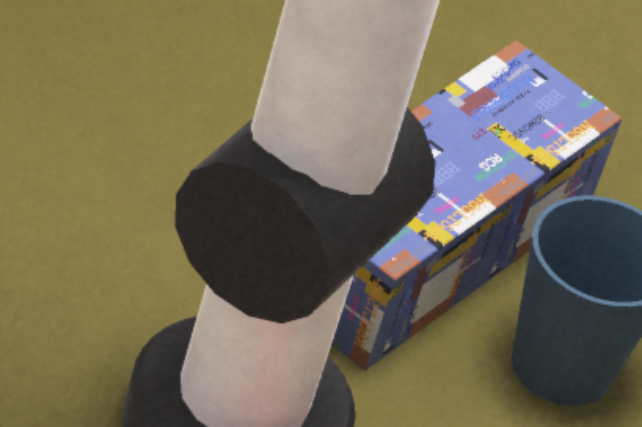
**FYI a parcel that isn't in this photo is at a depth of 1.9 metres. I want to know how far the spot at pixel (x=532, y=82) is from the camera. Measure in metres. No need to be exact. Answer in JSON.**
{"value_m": 2.3}

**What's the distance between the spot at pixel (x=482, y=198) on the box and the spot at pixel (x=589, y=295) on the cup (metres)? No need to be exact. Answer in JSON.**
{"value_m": 0.1}

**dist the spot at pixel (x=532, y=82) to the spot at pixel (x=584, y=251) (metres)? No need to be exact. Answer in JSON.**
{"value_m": 0.1}

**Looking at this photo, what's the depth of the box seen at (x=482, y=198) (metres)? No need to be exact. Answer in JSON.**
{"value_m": 2.2}

